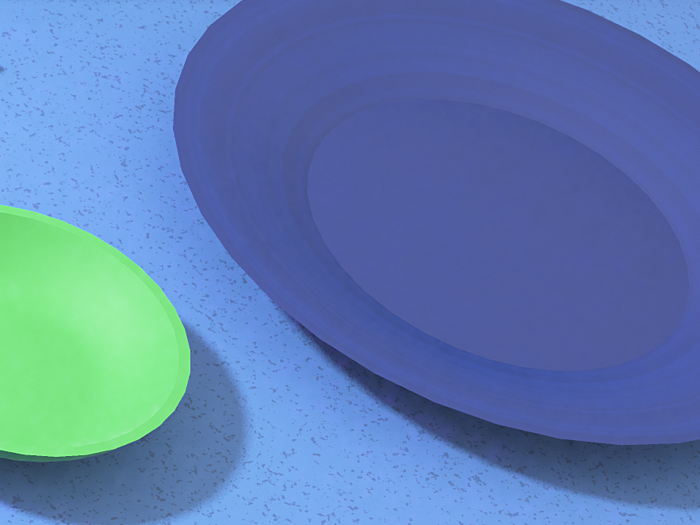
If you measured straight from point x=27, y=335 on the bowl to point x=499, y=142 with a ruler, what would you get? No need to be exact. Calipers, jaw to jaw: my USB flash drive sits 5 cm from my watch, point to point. 18 cm
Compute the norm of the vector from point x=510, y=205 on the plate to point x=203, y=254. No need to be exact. 10 cm
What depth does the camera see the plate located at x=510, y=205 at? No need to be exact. 109 cm
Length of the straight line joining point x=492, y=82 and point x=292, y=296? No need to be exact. 14 cm
